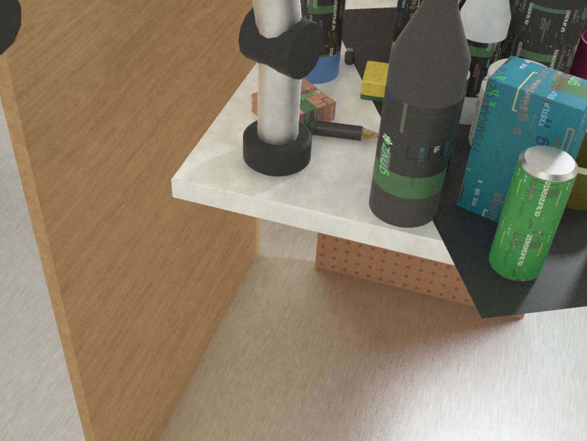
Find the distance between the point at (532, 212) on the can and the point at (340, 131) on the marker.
29.6 centimetres
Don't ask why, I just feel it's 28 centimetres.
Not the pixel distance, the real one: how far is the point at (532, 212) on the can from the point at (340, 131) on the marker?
29.6 centimetres
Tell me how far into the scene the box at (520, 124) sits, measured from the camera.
72.7 centimetres
